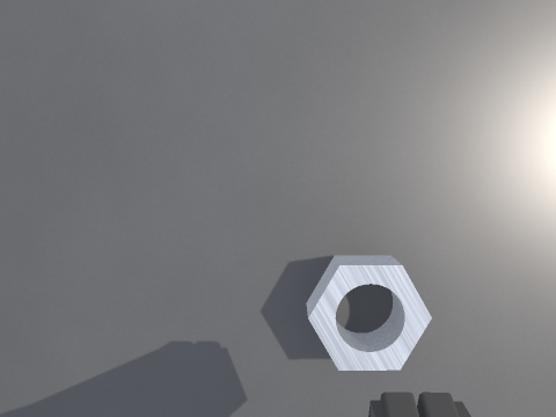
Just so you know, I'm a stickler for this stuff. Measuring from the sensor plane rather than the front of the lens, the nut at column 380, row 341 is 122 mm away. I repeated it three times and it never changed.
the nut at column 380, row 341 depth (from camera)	122 mm
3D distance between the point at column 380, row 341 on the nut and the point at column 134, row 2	104 mm
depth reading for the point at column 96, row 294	131 mm
